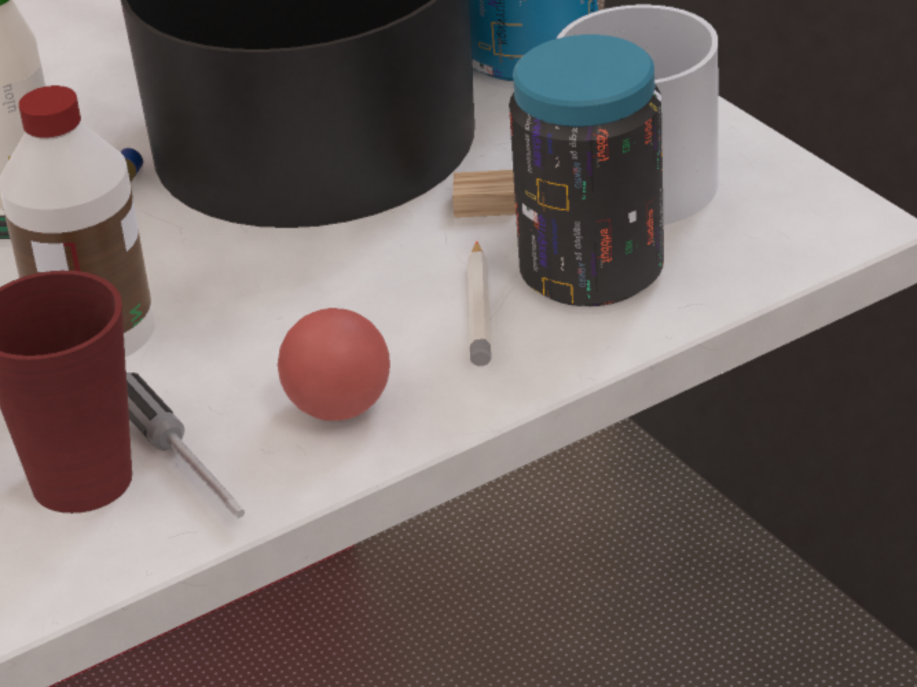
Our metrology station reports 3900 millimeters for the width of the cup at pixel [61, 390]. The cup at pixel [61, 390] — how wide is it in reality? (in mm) Roughly 62 millimeters. The 3900 millimeters figure must have the wrong number or unit.
